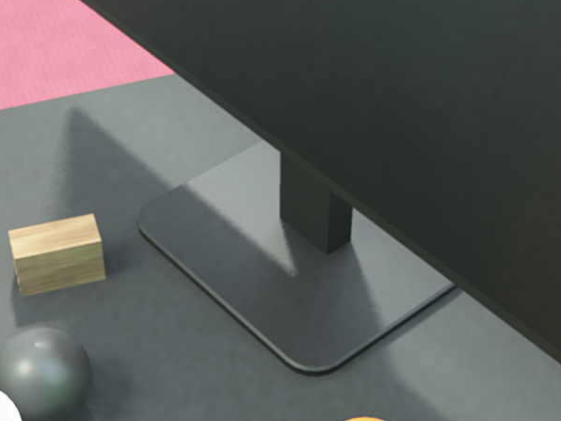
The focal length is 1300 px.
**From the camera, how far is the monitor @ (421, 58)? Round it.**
78 centimeters

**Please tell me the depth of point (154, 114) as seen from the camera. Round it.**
113 centimeters

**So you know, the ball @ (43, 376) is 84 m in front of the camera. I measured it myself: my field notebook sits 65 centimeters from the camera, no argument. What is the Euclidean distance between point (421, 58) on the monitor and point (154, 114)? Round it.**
40 centimeters

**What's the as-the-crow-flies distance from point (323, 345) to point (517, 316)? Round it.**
16 centimeters

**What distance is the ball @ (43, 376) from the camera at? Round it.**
It looks closer to 84 centimeters, so I'd double-check that 84 m.

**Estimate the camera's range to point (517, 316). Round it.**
82 centimeters

